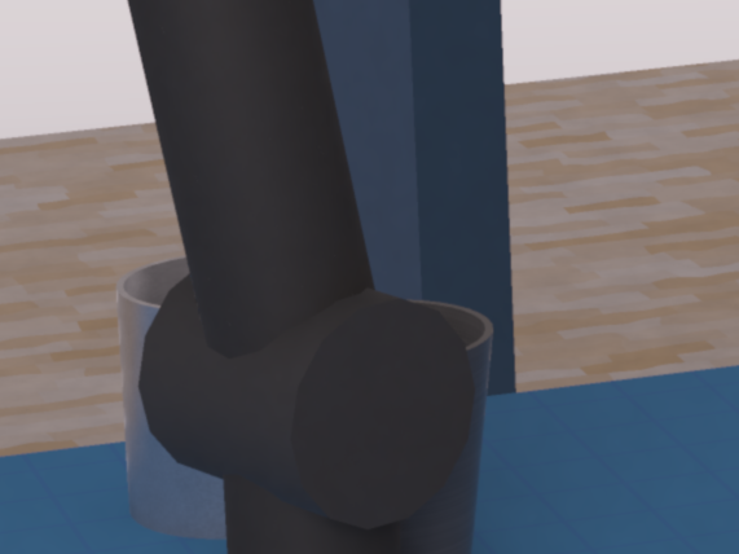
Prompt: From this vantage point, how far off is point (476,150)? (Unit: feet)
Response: roughly 14.8 feet

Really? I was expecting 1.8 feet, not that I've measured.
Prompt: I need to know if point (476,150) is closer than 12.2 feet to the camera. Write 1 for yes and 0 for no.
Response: 0

